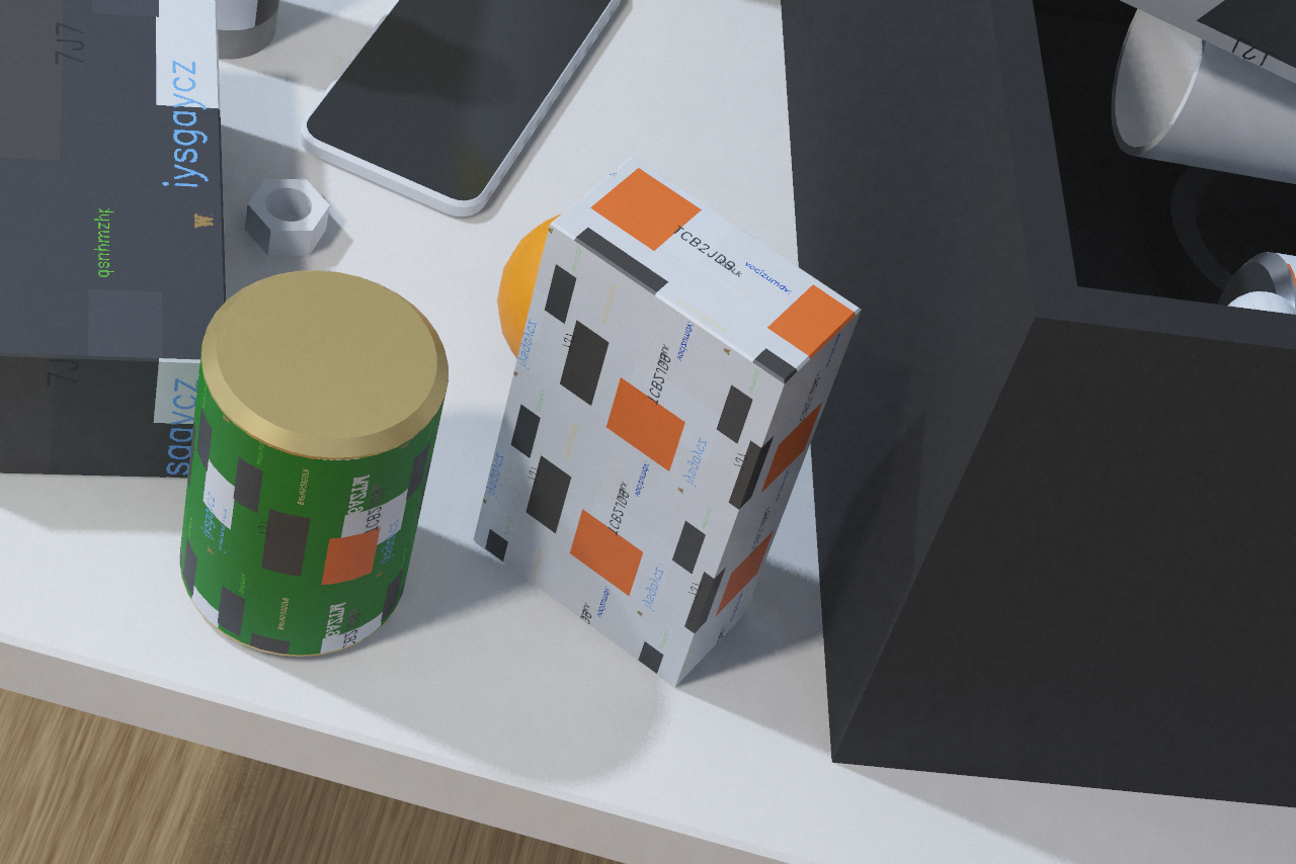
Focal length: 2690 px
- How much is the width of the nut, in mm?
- 29 mm
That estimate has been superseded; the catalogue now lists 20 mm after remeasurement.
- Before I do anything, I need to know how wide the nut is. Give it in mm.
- 20 mm
